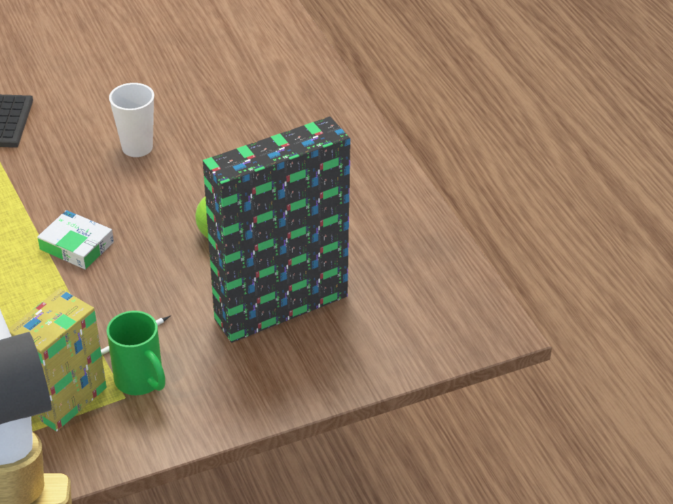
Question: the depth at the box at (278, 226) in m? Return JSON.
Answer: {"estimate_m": 1.99}

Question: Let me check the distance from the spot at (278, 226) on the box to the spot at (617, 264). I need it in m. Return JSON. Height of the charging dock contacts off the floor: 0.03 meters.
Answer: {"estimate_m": 1.52}

